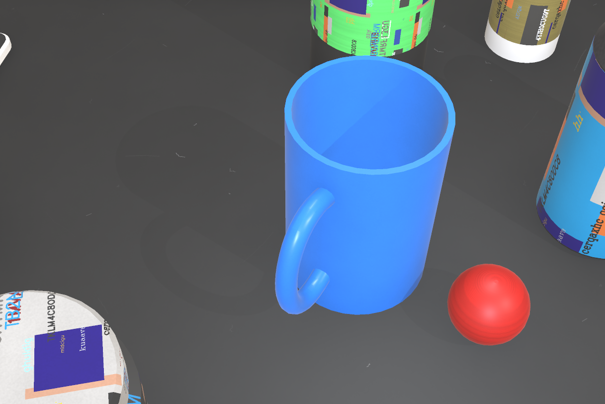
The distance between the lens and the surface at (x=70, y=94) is 52 cm.
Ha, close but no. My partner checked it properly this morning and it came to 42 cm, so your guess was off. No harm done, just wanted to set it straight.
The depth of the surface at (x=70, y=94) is 42 cm.
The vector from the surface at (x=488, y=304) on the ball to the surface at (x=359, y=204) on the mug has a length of 7 cm.
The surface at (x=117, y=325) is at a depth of 33 cm.
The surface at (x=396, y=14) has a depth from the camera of 37 cm.
